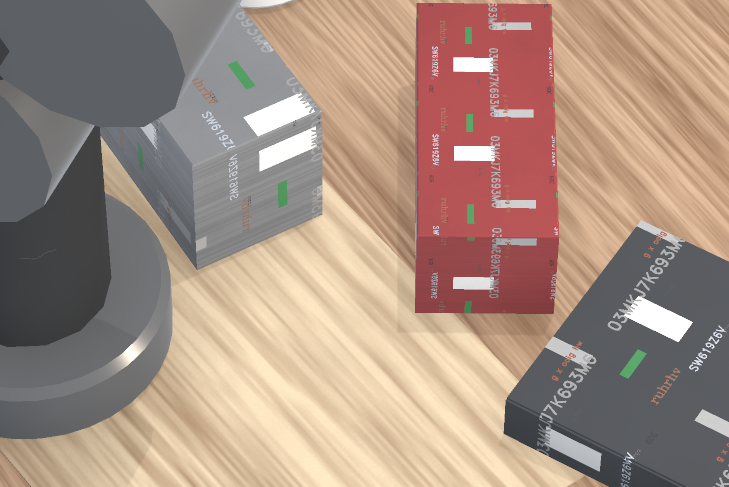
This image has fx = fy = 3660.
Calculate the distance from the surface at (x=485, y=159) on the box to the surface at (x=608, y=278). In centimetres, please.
approx. 8cm
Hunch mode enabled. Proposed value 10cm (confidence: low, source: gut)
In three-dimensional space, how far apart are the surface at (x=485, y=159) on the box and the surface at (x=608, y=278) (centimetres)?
approx. 8cm
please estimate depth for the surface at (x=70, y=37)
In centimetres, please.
approx. 136cm
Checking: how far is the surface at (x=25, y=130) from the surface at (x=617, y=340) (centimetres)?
approx. 30cm
